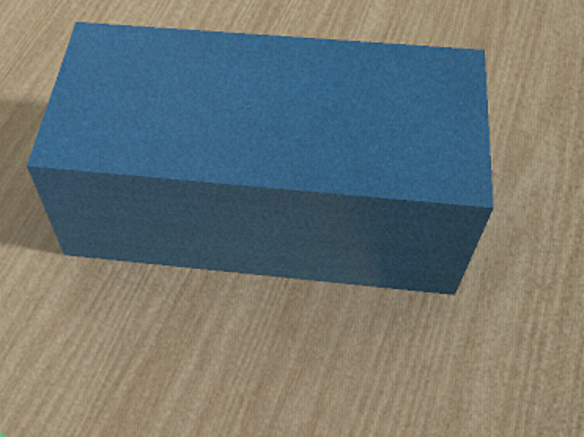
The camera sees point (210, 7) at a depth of 285 mm.
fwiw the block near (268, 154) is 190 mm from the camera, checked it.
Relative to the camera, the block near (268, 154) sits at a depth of 190 mm.
